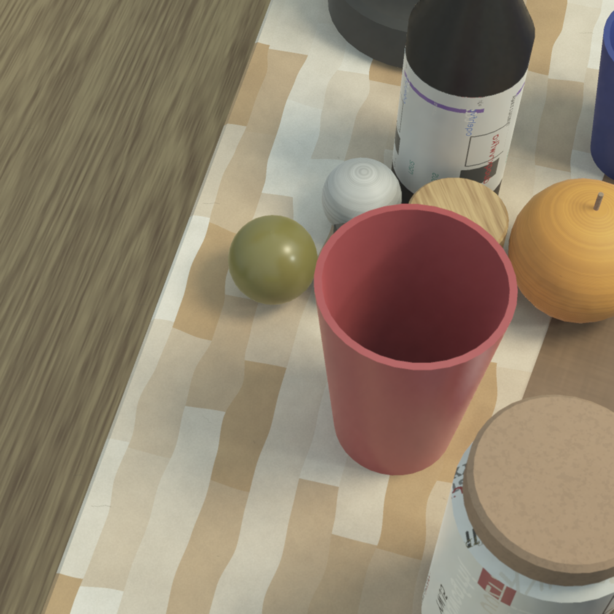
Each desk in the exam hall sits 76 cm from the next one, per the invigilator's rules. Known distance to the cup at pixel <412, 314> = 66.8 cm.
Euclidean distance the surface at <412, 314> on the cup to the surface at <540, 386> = 9.8 cm.
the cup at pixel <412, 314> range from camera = 66.8 cm.
